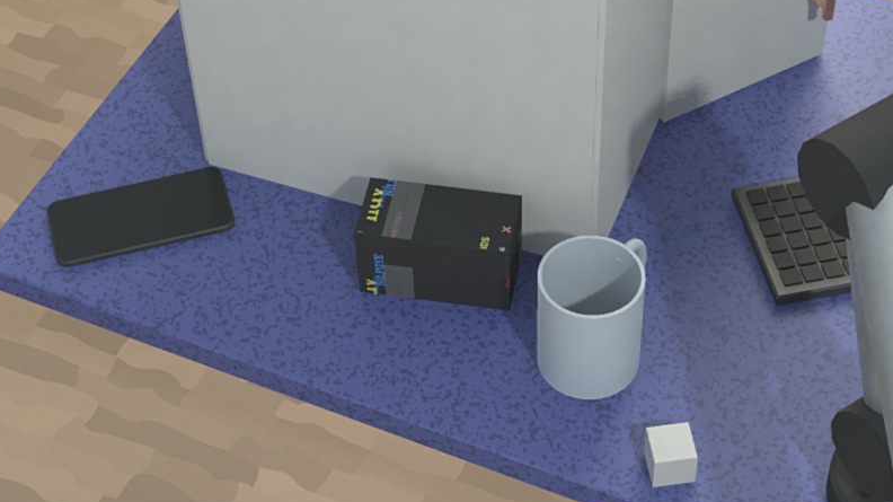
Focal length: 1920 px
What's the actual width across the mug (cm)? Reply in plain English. About 8 cm across.
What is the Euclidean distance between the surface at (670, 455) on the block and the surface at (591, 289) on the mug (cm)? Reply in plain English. 17 cm or so.
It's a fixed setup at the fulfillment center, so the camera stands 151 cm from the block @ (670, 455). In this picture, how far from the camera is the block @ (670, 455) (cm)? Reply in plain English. It's 151 cm.
